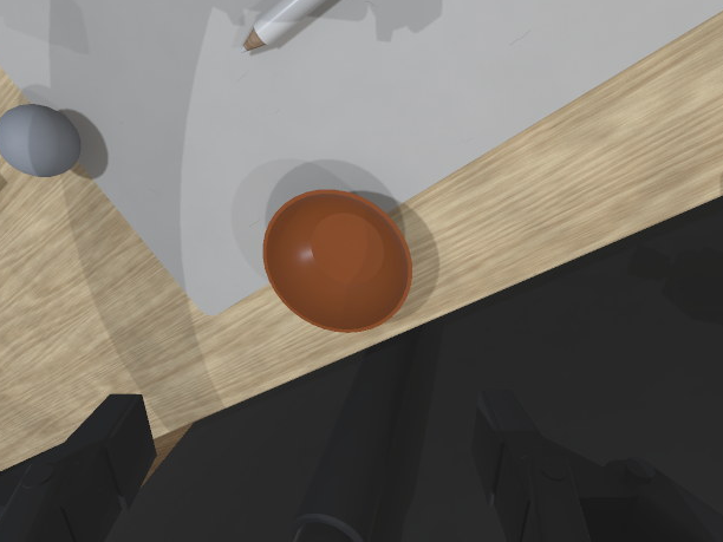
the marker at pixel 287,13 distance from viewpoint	0.288 m
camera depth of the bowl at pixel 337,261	0.369 m
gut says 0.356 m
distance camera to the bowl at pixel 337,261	0.369 m
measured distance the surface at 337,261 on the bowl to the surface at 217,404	0.235 m
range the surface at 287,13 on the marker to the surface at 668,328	0.592 m
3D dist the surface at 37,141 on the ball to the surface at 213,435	1.032 m
